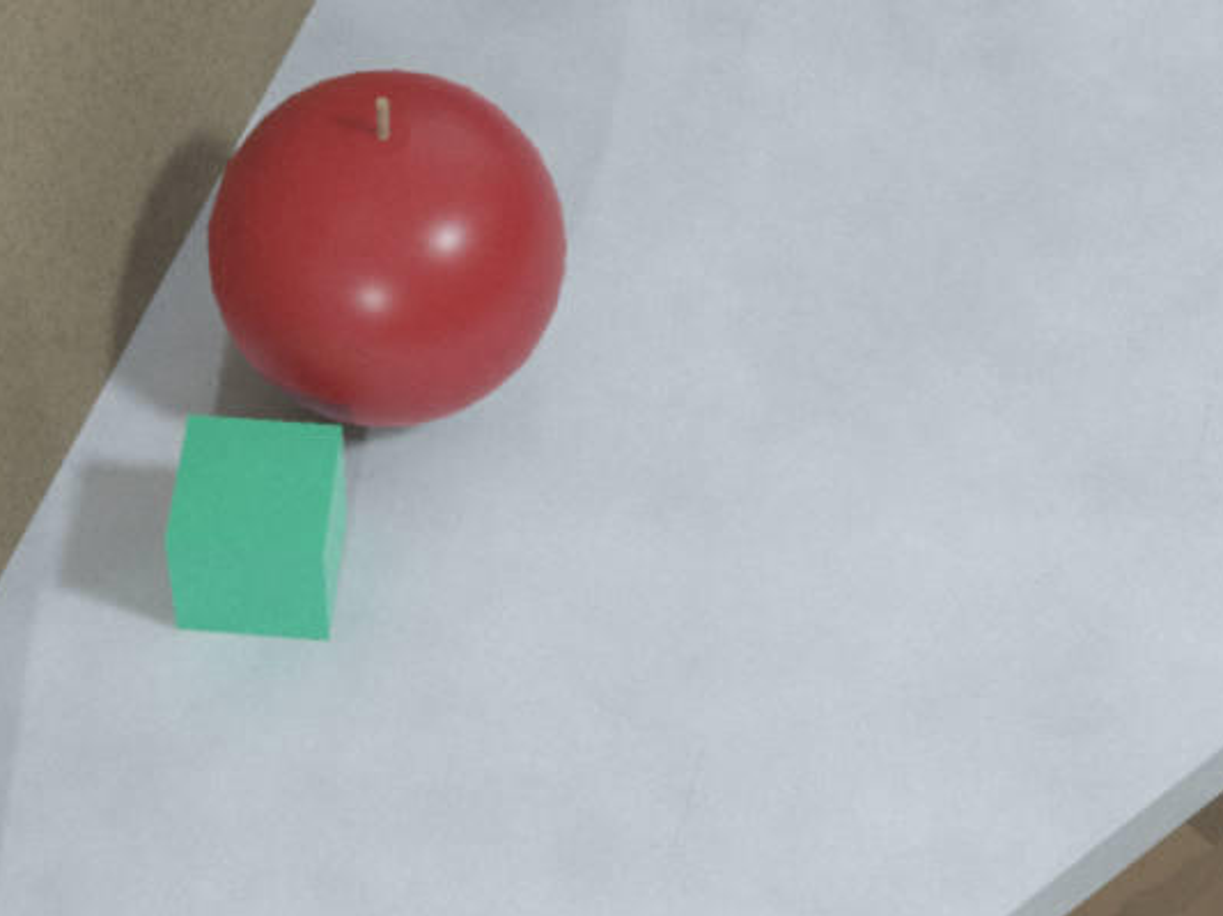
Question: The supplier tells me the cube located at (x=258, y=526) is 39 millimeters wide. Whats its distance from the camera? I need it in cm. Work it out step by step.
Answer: True size ~ 3.9 cm (as stated)
Edge pixels: (171, 520), (343, 534)
Size in pixels = sqrt((343 - 171)**2 + (534 - 520)**2) = 173 px
Focal length ~ 3100 px
Distance from the camera = focal length * true size / size in pixels = 3100 * 3.9 / 173 = 69.9 cm
